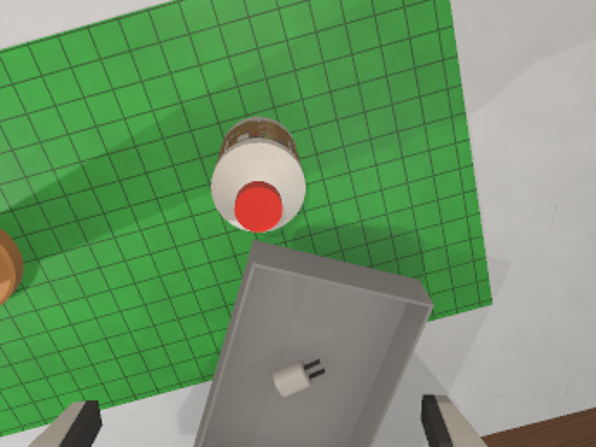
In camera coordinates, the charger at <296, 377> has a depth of 51.2 centimeters.
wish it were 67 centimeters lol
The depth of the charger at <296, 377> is 51.2 centimeters.
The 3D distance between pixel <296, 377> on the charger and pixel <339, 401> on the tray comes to 7.3 centimeters.
